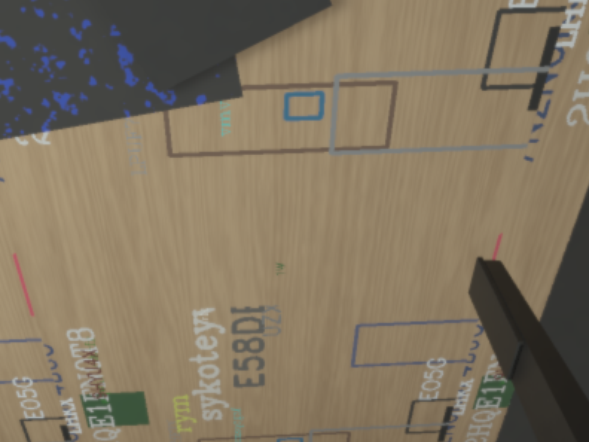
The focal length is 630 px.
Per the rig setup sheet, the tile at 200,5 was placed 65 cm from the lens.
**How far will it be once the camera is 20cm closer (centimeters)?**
45

